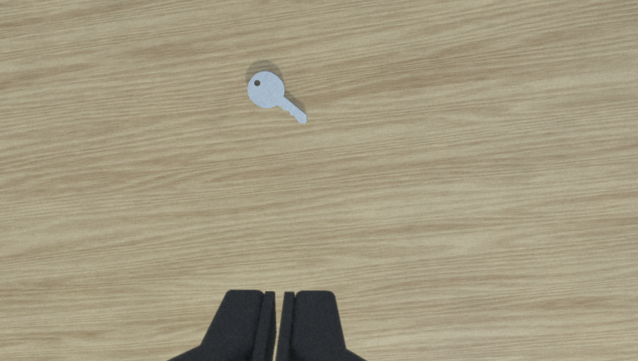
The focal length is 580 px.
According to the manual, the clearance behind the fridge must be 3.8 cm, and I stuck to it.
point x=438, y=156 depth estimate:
38.1 cm
